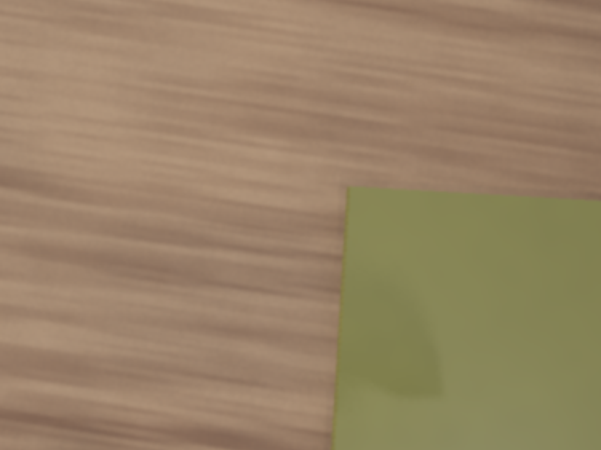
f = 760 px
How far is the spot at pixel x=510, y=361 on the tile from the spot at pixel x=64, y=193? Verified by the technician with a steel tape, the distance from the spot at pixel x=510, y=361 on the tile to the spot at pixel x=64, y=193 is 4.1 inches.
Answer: 4.1 inches.
